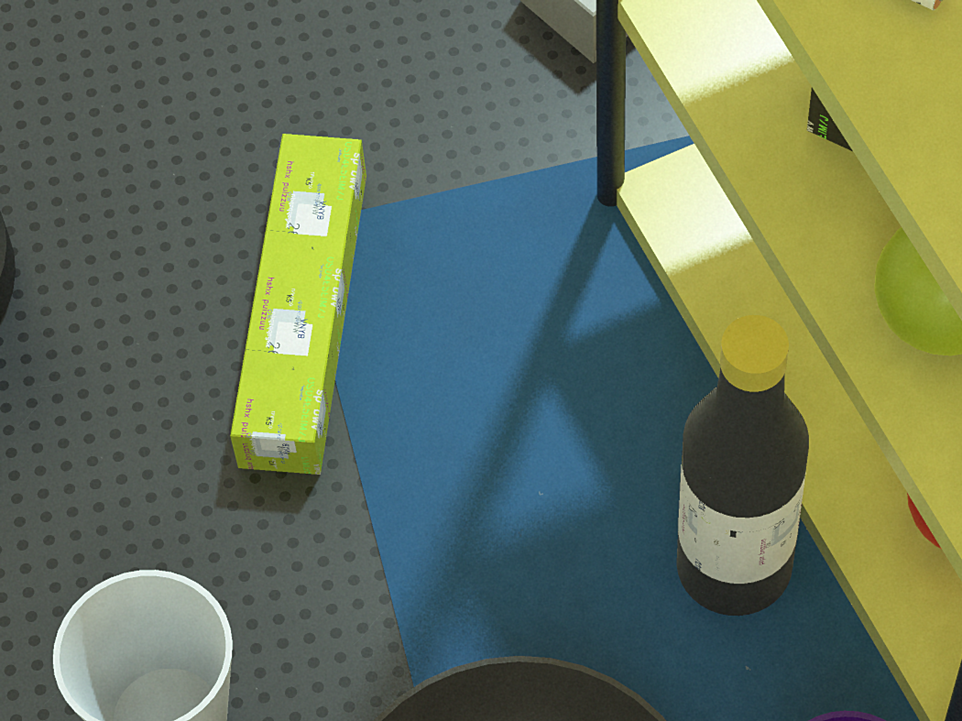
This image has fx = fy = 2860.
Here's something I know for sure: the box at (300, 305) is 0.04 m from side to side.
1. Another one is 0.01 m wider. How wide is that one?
That comes to 0.05 m.
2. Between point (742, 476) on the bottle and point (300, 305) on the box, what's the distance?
It comes to 0.25 m.
